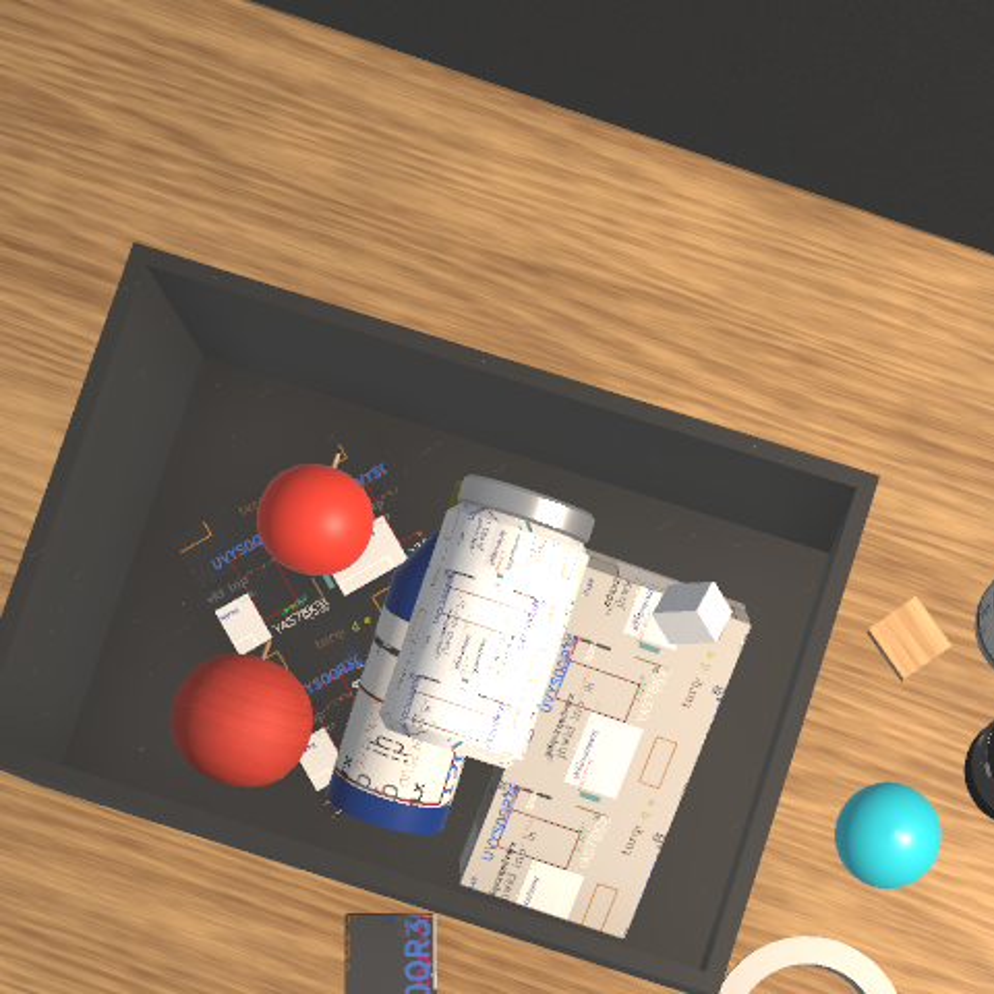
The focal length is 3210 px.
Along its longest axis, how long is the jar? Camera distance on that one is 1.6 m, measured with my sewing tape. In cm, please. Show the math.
Distance from the camera = 160.0 cm (your figure)
Endpoints: (446, 749), (532, 491)
Size in the image = √((532 - 446)² + (749 - 491)²) = 272 px
Real size = distance from the camera · size in the image / focal length = 160.0 · 272 / 3210 = 13.6 cm
